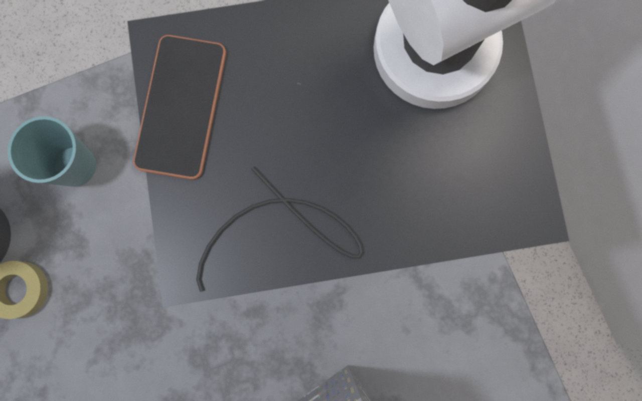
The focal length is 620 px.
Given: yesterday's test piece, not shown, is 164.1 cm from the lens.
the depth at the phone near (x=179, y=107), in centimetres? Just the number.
68.7
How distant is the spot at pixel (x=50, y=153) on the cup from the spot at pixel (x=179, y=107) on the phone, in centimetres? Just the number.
14.6
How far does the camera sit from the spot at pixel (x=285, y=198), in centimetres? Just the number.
67.8
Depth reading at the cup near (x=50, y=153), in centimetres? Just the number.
66.8
